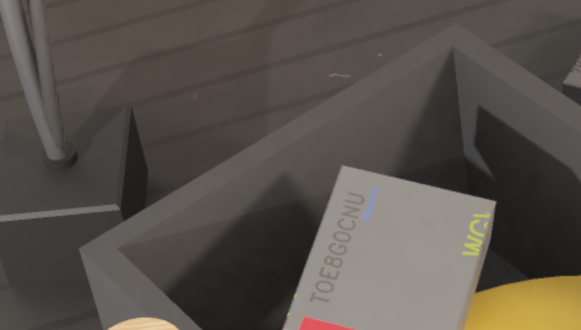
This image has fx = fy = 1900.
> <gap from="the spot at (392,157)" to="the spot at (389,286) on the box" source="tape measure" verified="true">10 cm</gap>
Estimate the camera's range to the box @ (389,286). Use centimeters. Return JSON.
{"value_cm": 66.4}
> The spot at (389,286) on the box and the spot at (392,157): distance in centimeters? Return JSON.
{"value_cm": 10}
